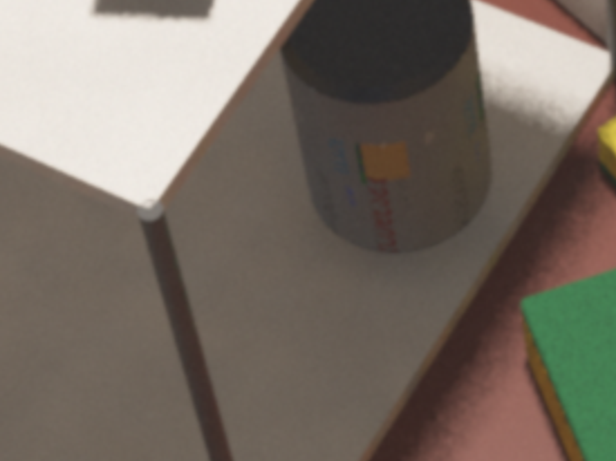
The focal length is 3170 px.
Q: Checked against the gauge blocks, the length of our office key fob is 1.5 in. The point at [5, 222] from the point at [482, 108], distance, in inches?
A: around 8.1 in
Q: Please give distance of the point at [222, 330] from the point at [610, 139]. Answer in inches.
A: around 6.7 in
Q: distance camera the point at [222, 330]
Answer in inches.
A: around 49 in
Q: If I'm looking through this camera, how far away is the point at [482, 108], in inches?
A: around 48.1 in
